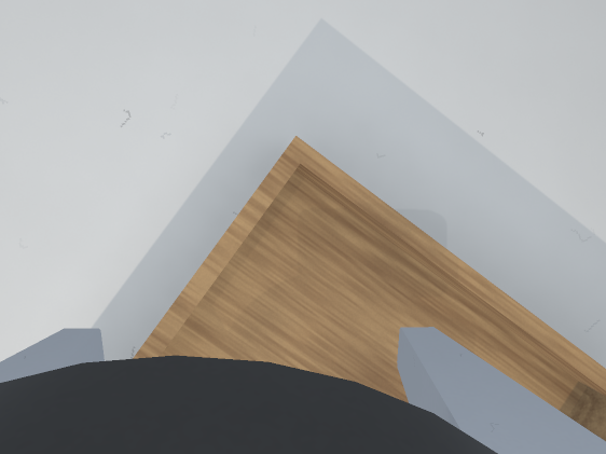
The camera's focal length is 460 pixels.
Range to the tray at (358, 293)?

200 millimetres

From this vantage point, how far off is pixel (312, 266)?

198 millimetres

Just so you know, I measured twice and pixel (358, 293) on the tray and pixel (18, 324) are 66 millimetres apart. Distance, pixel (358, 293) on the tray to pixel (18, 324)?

66 millimetres

